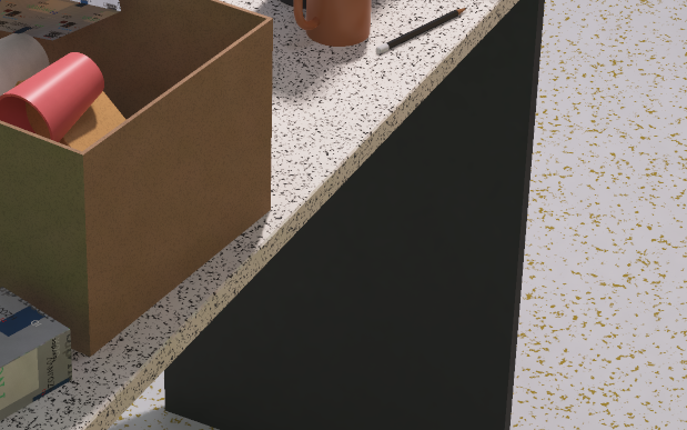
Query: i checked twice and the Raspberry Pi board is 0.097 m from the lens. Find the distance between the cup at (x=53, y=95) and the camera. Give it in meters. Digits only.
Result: 2.26
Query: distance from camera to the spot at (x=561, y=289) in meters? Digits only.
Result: 3.88
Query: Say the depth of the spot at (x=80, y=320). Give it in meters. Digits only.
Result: 2.24
